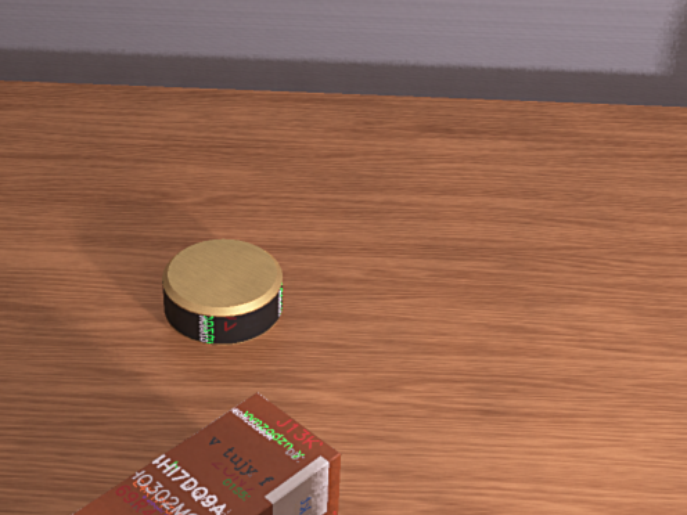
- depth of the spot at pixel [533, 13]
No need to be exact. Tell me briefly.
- Looks like 127 centimetres.
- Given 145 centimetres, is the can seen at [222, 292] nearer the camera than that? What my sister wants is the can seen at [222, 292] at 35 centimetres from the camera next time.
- Yep.
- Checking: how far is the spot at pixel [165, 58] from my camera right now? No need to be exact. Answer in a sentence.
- It's about 131 centimetres away.
